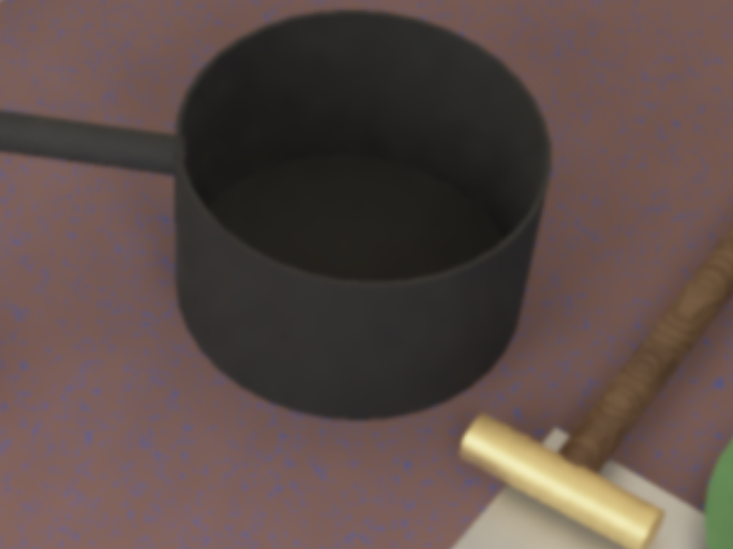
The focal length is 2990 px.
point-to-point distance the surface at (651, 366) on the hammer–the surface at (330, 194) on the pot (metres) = 0.22
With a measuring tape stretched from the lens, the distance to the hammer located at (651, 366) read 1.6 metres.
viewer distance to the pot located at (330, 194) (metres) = 1.69
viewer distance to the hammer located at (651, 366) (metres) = 1.6
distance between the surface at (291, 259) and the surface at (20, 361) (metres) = 0.16
